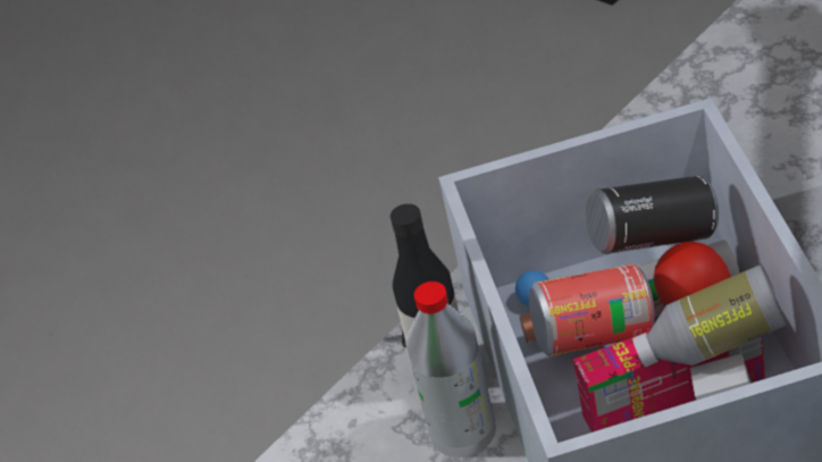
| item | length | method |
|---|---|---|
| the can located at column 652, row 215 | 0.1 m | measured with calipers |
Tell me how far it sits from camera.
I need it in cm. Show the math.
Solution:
Real span ≈ 10.0 cm (from the question)
Endpoints: (587, 223), (718, 205)
Span in pixels = √((718 - 587)² + (223 - 205)²) = 132 px
Focal length ≈ 1830 px
Distance = focal length × real span / span in pixels = 1830 × 10.0 / 132 = 138.6 cm
